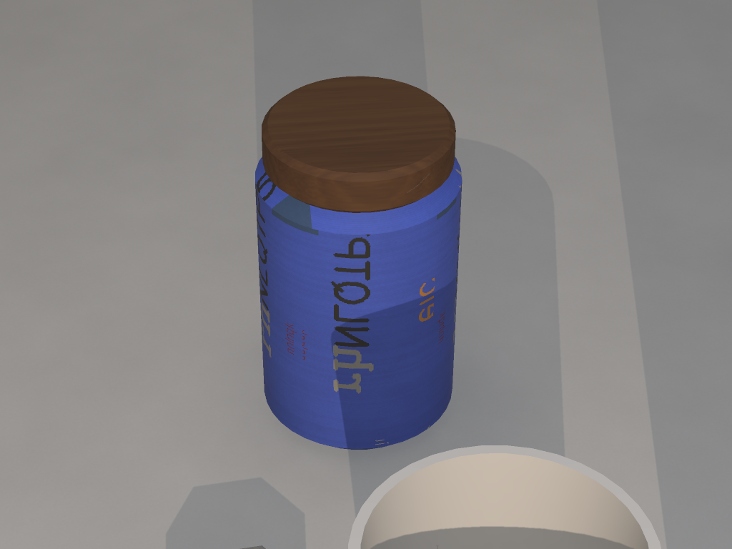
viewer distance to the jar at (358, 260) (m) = 0.523
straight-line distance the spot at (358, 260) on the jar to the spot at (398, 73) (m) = 0.28
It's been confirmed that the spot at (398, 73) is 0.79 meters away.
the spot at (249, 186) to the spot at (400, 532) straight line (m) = 0.309
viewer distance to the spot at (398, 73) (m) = 0.79
